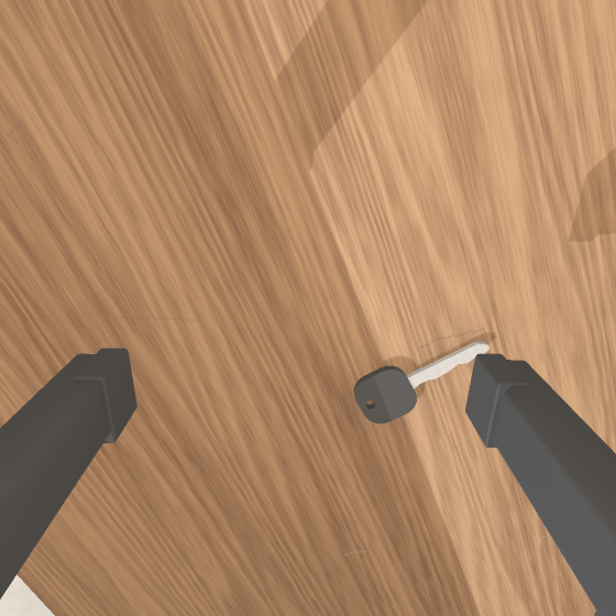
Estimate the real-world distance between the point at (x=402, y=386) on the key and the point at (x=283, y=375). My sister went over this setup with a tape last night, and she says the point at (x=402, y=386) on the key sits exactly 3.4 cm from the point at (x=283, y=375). 3.4 cm
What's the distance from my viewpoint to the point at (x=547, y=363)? About 12 cm
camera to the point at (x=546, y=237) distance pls About 10.7 cm
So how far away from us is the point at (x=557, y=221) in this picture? About 10.6 cm
